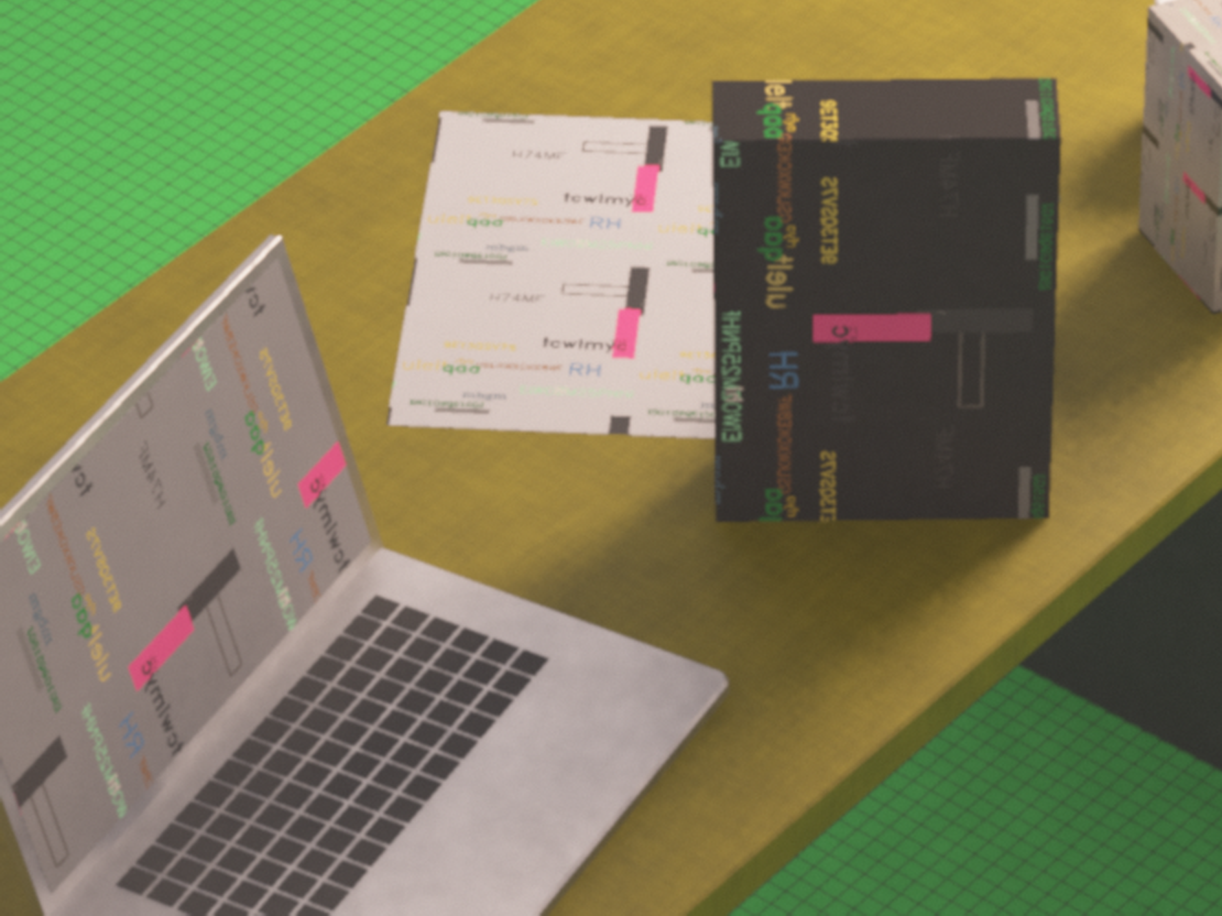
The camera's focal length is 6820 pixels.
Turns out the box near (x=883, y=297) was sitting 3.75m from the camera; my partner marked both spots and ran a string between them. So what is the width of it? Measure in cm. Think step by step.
Depth = 375.0 cm (given)
Opposite edges: (713, 301), (1055, 298)
Apparent span = sqrt((1055 - 713)**2 + (301 - 298)**2) = 342 px
True span = depth * apparent span / focal length = 375.0 * 342 / 6820 = 18.8 cm
